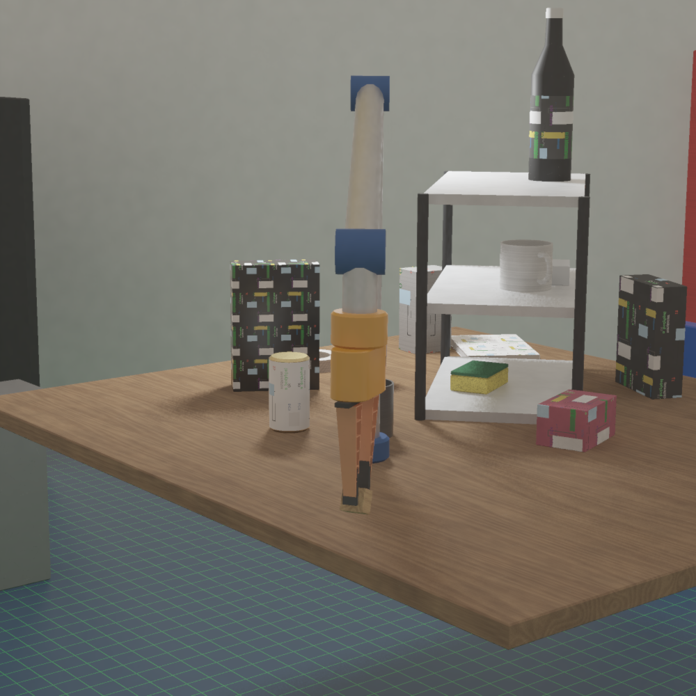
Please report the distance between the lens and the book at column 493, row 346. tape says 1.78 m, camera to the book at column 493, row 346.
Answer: The camera is 1.78 m from the book at column 493, row 346.
